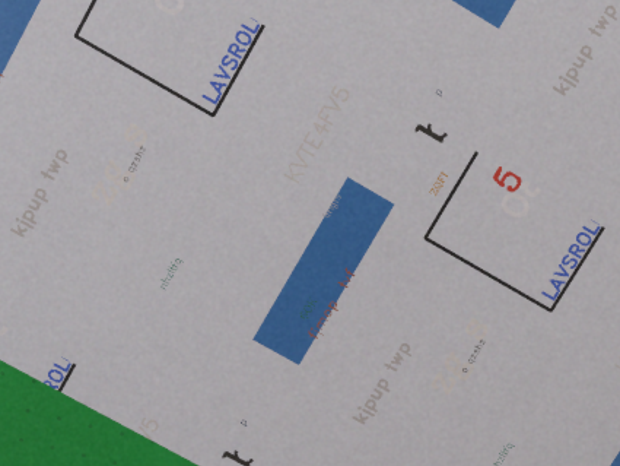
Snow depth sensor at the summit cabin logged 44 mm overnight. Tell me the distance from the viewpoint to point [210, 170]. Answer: 221 mm
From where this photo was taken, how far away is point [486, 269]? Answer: 221 mm
